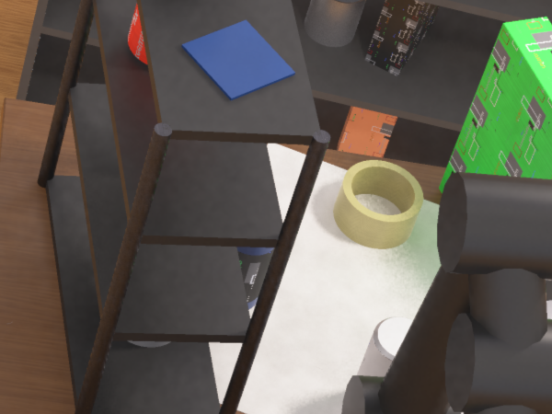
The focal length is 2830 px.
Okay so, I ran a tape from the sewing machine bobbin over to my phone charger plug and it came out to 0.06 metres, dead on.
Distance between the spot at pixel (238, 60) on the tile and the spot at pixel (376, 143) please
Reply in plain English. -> ~1.88 metres
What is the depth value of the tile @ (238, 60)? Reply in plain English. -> The camera is 2.75 metres from the tile @ (238, 60).
